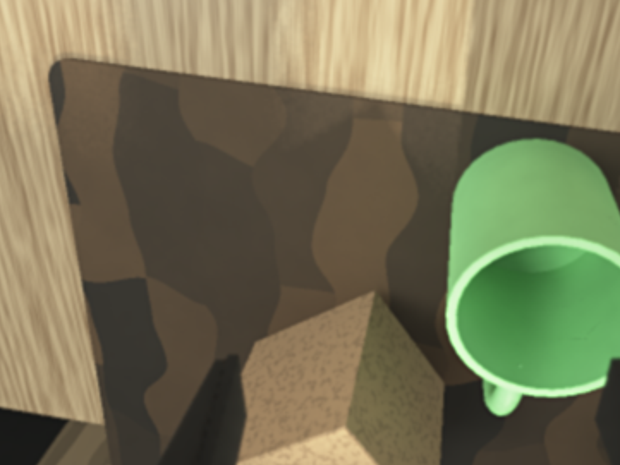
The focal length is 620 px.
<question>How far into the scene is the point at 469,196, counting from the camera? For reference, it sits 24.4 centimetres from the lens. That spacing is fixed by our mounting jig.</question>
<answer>24.4 centimetres.</answer>
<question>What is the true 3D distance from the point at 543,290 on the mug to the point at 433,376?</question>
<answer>Roughly 8.5 centimetres.</answer>
